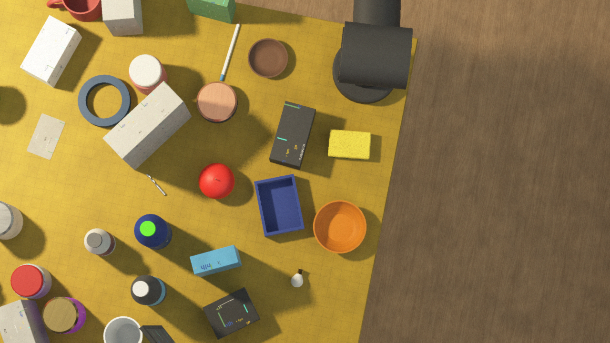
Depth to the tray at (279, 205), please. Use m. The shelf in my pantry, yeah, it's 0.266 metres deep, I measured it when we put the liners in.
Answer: 3.06 m
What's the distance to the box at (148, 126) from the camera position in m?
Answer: 2.86 m
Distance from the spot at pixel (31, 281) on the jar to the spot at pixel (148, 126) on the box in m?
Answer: 0.4 m
